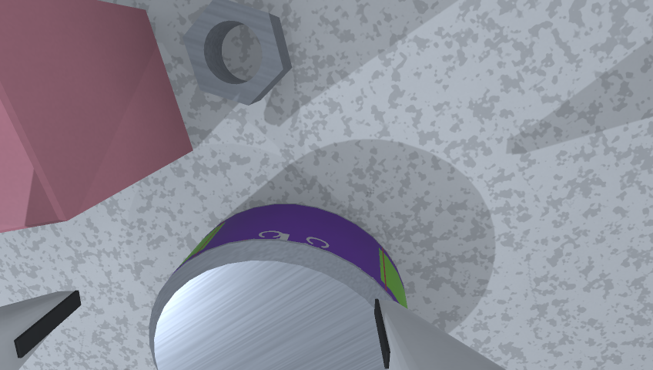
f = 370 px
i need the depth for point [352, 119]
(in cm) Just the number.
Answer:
11.9
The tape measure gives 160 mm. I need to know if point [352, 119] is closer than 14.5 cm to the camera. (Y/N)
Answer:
N
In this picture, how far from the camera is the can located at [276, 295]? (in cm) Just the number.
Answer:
13.8
